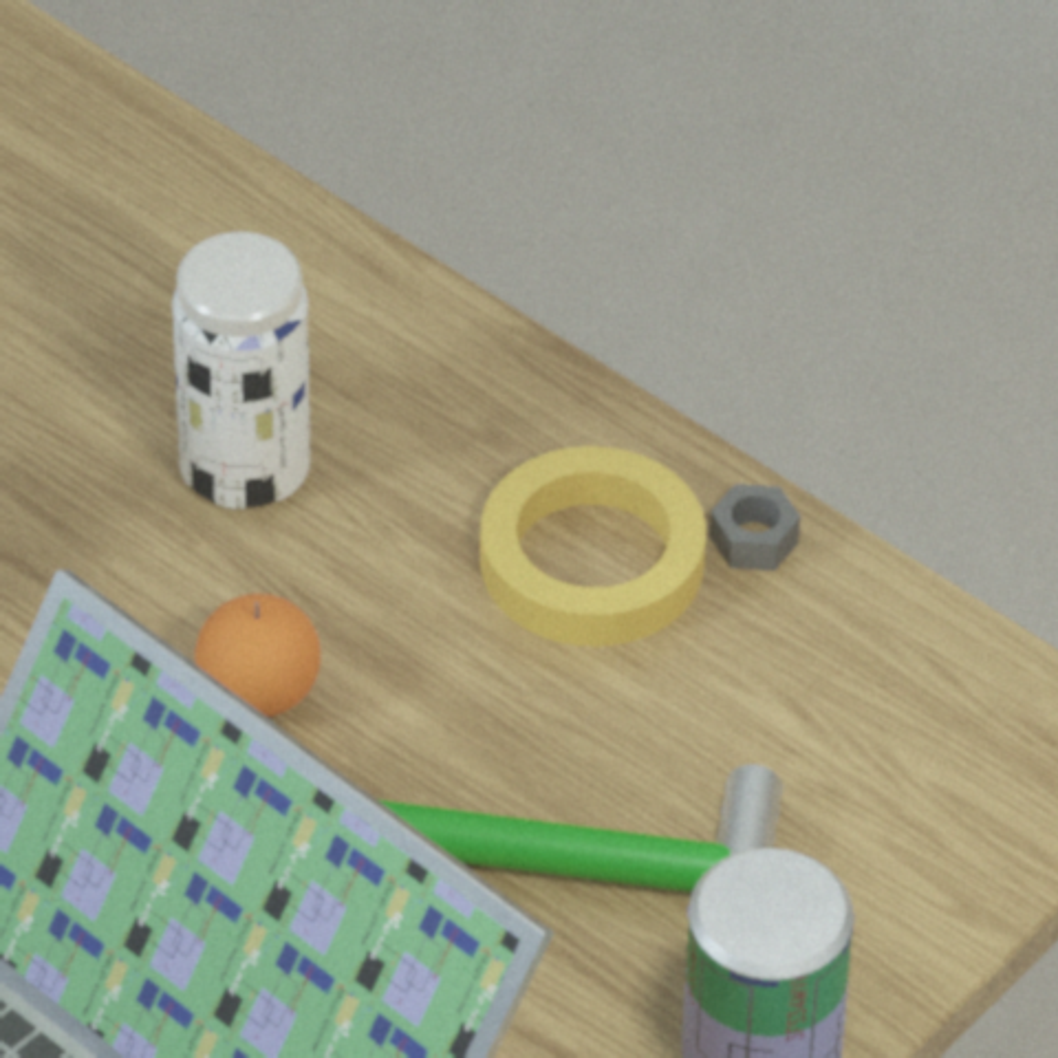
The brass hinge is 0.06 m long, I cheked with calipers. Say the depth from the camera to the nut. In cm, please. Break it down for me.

Actual size ≈ 4.3 cm
Opposite edges: (710, 526), (799, 526)
Size in the image = 799 - 710 = 89 px
Focal length ≈ 6220 px
Depth = focal length * actual size / size in the image = 6220 * 4.3 / 89 = 300.5 cm
